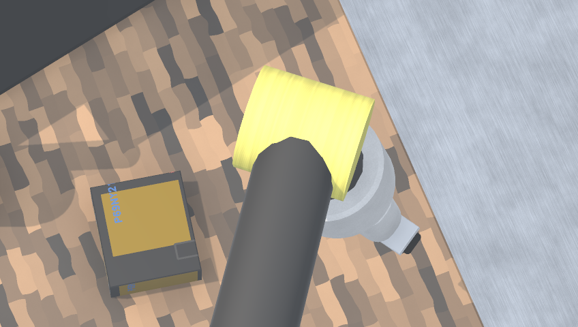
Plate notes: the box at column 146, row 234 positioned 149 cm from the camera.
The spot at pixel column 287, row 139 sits 111 cm from the camera.
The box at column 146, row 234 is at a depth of 149 cm.
